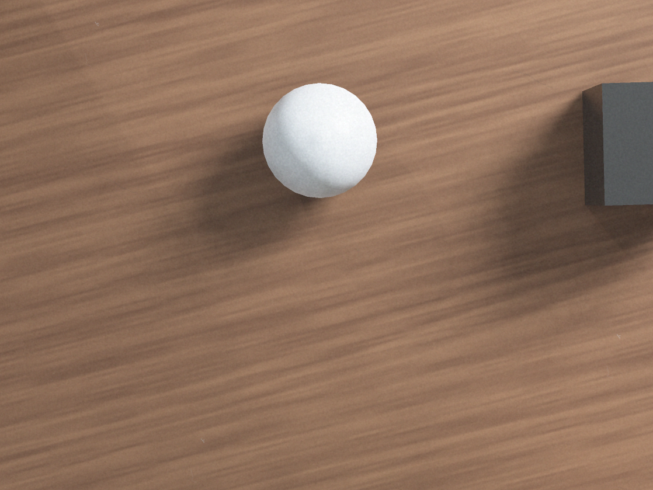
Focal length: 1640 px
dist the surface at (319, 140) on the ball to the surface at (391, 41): 6 centimetres
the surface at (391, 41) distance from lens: 59 centimetres
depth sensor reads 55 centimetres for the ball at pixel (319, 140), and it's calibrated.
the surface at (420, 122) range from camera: 59 centimetres
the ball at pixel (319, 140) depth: 55 centimetres
